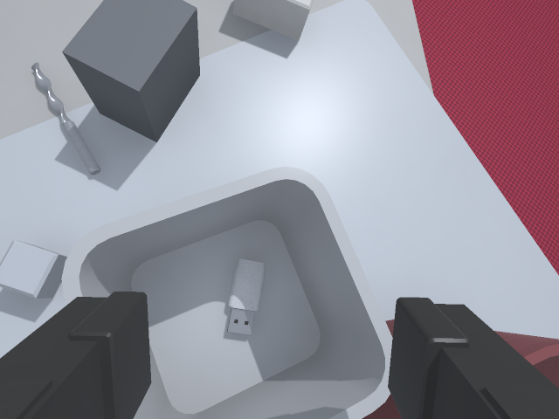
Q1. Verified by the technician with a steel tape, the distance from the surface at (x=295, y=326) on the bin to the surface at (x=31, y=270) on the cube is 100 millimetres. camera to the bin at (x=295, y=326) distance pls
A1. 149 millimetres

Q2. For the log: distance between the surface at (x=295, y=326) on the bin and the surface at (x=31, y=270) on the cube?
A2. 100 millimetres

